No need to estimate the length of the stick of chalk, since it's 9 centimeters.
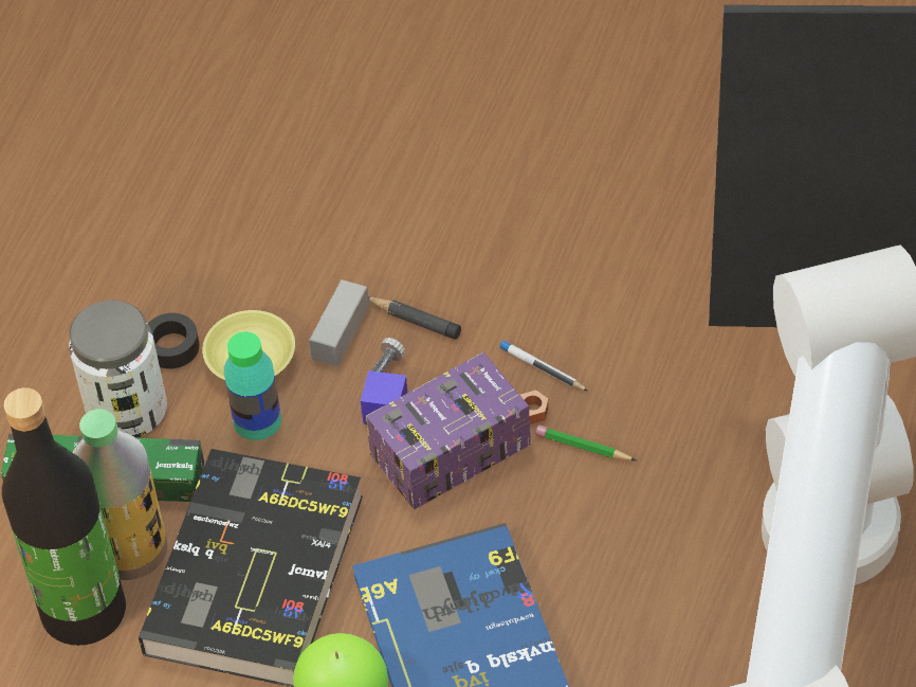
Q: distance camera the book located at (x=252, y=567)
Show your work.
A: Real size ≈ 14.4 cm
Opposite edges: (176, 540), (329, 593)
Size in the image = √((329 - 176)² + (593 - 540)²) = 162 px
Focal length ≈ 2720 px
Depth = focal length · real size / size in the image = 2720 · 14.4 / 162 = 241.8 cm
